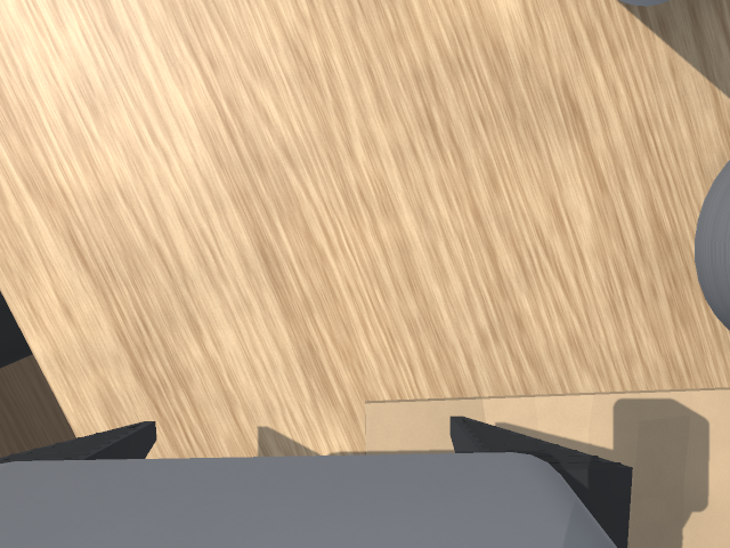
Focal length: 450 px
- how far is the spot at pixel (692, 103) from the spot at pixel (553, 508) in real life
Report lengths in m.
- Looks like 0.217 m.
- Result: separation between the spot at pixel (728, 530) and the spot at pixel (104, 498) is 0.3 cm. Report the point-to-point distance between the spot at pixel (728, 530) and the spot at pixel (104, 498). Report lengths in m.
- It looks closer to 0.297 m, so I'd double-check that 0.3 cm.
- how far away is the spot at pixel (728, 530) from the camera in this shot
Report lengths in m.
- 0.236 m or so.
